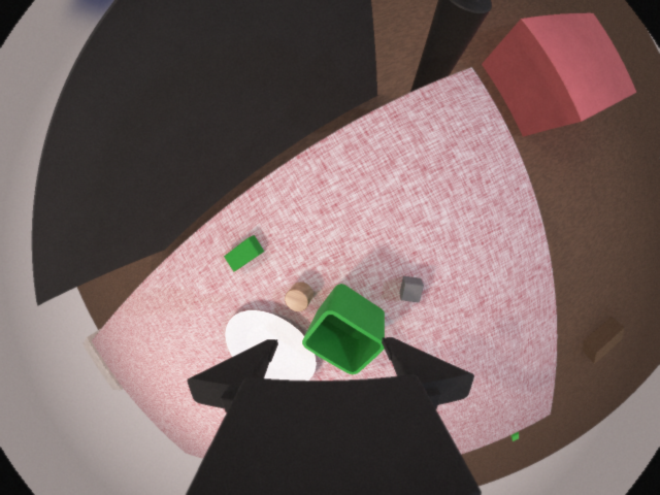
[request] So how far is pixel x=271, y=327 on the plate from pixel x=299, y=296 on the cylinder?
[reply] ~115 mm
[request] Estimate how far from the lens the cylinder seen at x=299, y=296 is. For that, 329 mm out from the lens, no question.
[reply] 329 mm
